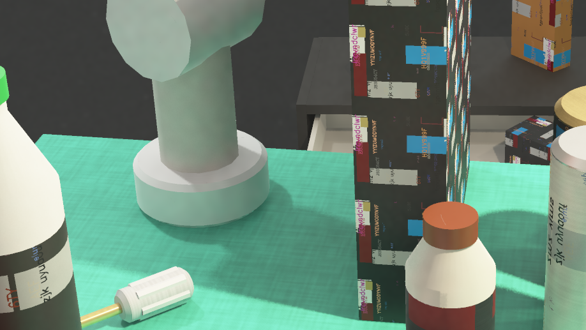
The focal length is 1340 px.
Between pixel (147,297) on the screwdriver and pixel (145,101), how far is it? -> I get 245 centimetres.
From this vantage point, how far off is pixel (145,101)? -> Approximately 326 centimetres.
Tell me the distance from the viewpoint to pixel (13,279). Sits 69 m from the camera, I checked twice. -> 69 m can't be right. It looks like about 69 centimetres.
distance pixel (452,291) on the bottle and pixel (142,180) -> Roughly 30 centimetres.
